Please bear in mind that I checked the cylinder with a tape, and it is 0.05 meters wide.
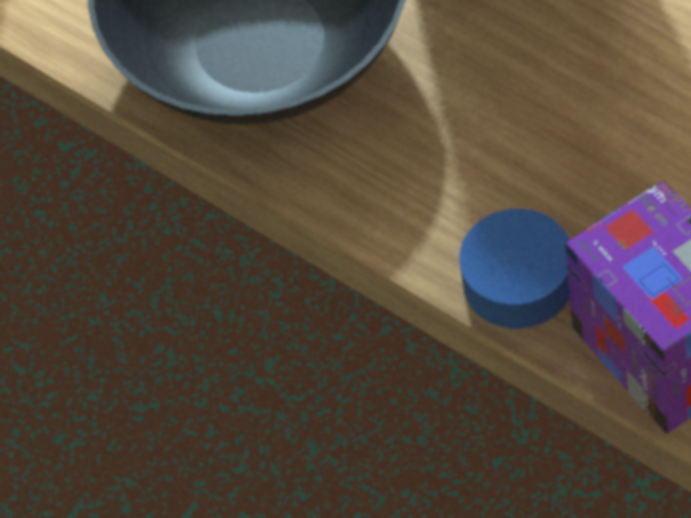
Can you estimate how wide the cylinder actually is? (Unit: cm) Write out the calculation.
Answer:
Actual size ≈ 5.0 cm (given)
No estimate is needed, so the answer is 5.0 cm.
